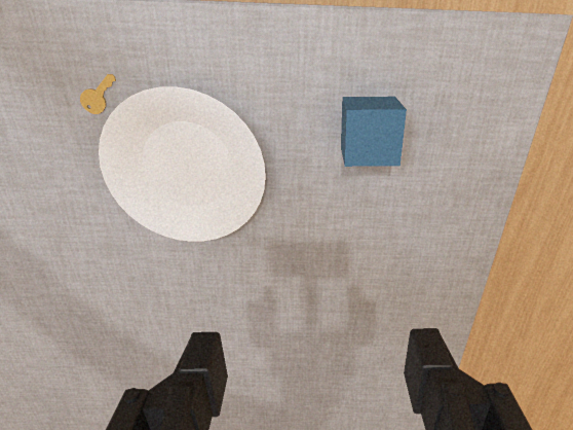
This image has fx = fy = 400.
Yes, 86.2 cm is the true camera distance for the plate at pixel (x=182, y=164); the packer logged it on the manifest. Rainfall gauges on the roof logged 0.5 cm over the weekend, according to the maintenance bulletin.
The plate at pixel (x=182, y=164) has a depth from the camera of 86.2 cm.
